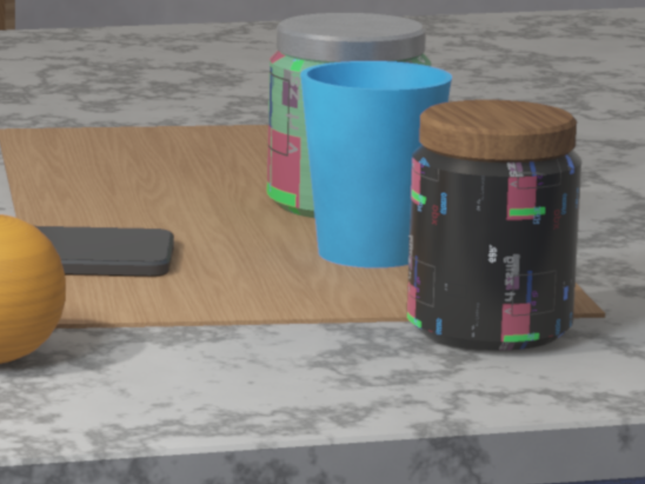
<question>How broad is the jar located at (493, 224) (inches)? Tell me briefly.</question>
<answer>I'd say 2.9 inches.</answer>
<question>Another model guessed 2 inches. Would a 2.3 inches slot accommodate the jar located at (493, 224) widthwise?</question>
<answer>No.</answer>
